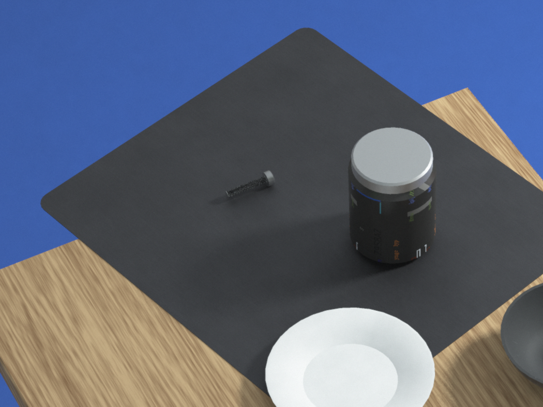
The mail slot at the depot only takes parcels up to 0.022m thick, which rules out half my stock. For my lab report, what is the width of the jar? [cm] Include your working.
Depth ≈ 246.0 cm
Opposite edges: (348, 195), (436, 195)
Size in the image = 436 - 348 = 88 px
Focal length ≈ 2540 px
Real size = depth · size in the image / focal length = 246.0 · 88 / 2540 = 8.5 cm
